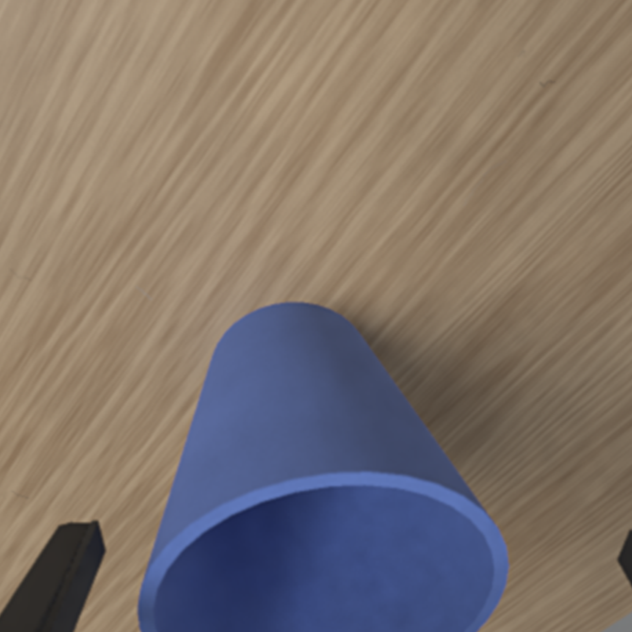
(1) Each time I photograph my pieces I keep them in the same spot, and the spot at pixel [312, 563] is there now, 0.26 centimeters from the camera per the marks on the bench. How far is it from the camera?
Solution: About 15.1 centimeters, going by the photo. Is 0.26 centimeters a typo?
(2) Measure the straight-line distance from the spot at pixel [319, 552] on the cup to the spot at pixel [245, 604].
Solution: Approx. 2.6 centimeters
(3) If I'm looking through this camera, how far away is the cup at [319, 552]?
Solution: Approx. 15.4 centimeters
